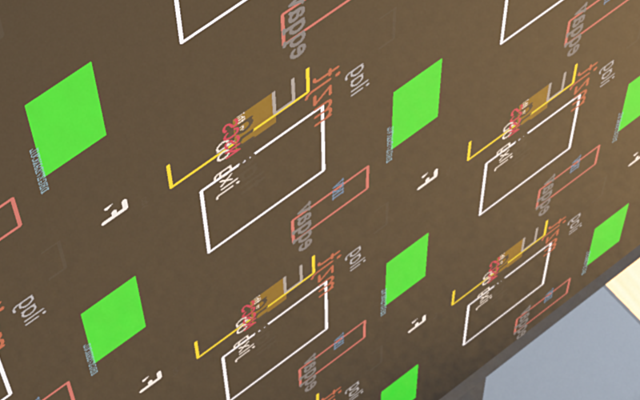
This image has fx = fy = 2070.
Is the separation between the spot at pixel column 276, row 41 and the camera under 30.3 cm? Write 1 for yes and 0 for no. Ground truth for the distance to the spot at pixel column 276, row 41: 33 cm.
0
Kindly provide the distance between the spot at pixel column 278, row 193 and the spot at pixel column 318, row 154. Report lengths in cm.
1 cm
